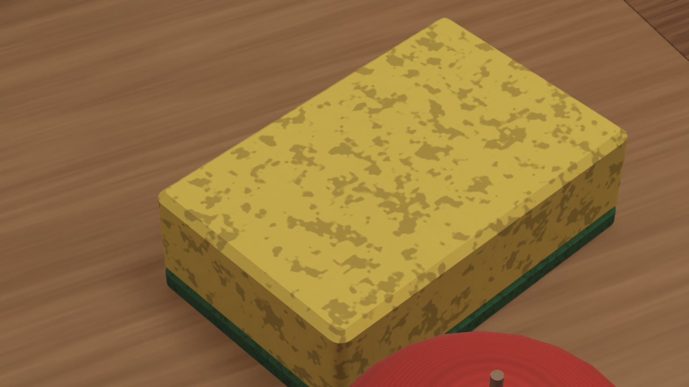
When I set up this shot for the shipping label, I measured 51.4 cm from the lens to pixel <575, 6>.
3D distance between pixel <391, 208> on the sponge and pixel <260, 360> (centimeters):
4.8
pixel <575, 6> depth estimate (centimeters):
51.4
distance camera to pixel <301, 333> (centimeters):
39
